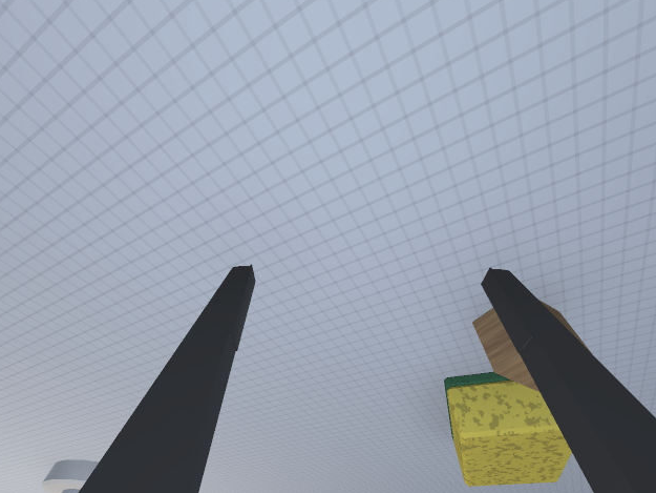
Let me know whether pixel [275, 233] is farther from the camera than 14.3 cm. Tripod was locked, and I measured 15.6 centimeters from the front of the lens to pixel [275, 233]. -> Yes
